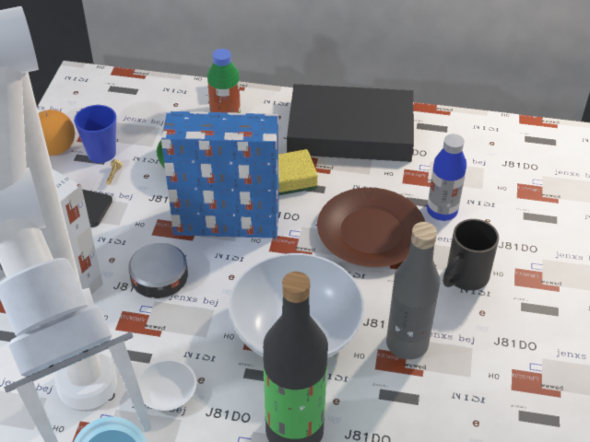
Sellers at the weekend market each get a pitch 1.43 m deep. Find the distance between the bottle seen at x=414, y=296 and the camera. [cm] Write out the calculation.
True size: about 5.7 cm
Edge pixels: (393, 286), (437, 294)
Apparent size = sqrt((437 - 393)^2 + (294 - 286)^2) = 45 px
Focal length: about 960 px
Distance = focal length * true size / apparent size = 960 * 5.7 / 45 = 121.6 cm
